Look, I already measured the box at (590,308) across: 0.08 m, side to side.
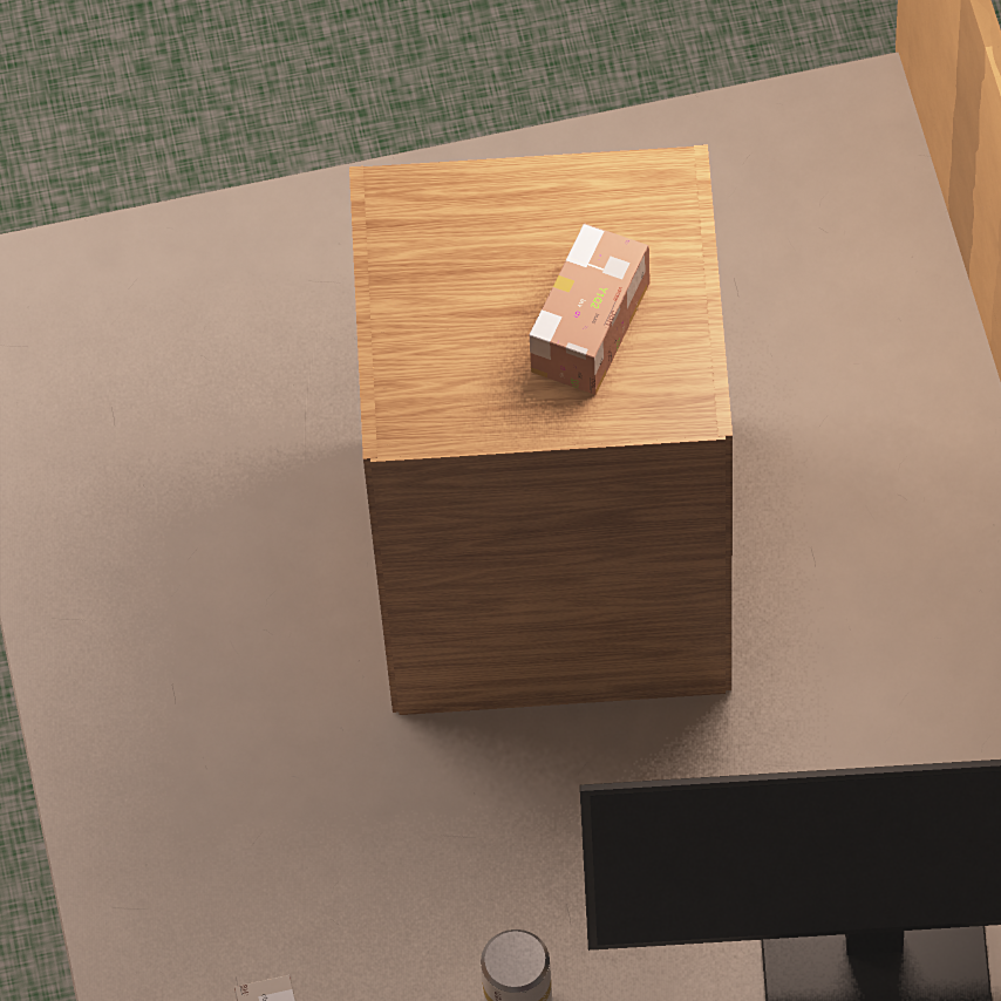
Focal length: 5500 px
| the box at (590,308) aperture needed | 0.08 m |
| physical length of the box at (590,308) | 0.15 m |
